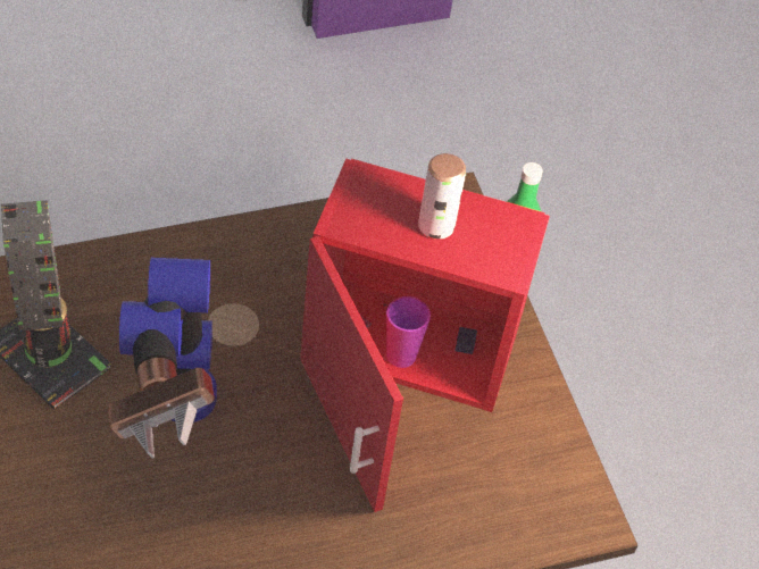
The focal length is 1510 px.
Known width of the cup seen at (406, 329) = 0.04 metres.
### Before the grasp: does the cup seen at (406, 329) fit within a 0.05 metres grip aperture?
Yes.

